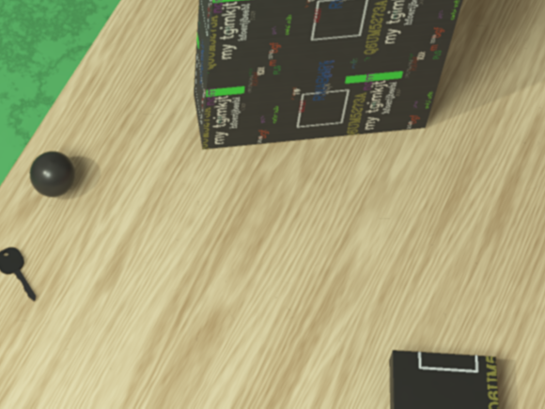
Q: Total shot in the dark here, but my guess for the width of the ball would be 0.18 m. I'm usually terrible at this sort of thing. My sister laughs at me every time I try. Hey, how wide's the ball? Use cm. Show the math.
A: Depth ~ 136.4 cm
Edges: (29, 173), (75, 173)
Span in the image = 75 - 29 = 46 px
Focal length ~ 1610 px
True span = depth * span in the image / focal length = 136.4 * 46 / 1610 = 3.9 cm
